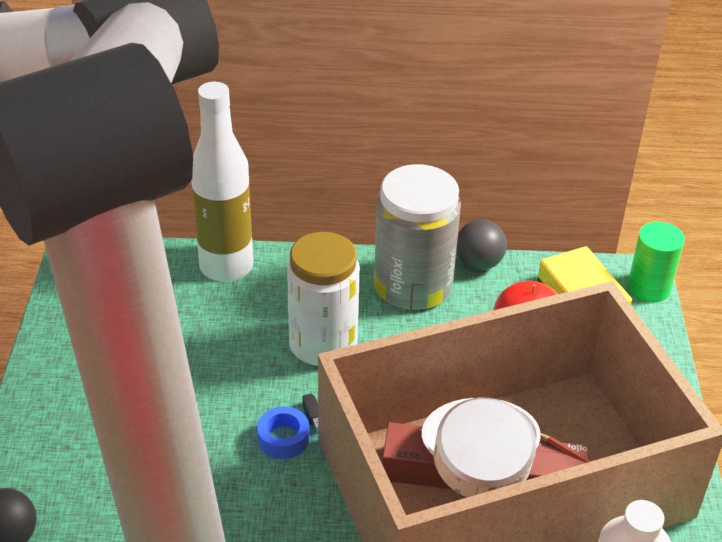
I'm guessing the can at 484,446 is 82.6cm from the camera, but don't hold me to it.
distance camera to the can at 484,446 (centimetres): 101.8
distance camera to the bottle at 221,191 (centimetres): 124.5
